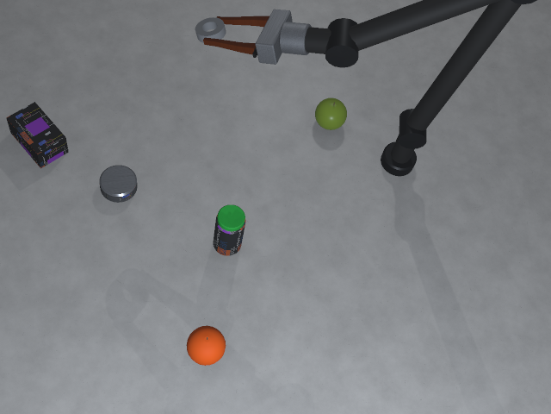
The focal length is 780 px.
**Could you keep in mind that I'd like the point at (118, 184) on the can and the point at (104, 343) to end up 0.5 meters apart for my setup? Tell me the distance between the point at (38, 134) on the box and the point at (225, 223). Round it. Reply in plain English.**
They're about 0.5 meters apart.

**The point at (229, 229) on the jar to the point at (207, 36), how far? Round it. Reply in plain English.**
Straight line: 0.4 meters.

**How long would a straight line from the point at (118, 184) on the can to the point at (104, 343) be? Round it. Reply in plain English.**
Somewhere around 0.4 meters.

